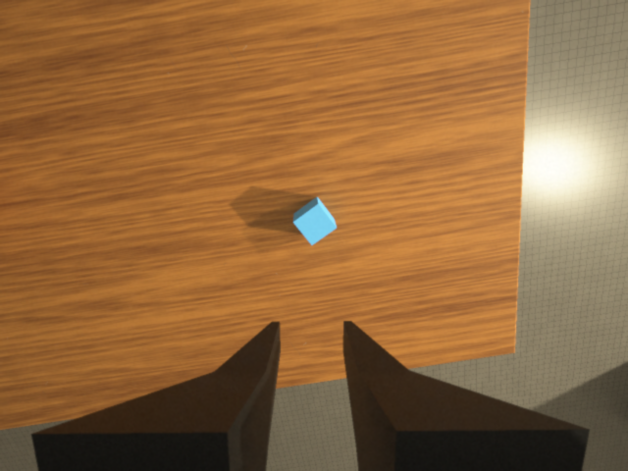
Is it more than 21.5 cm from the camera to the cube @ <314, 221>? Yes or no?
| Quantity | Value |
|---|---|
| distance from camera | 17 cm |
No.
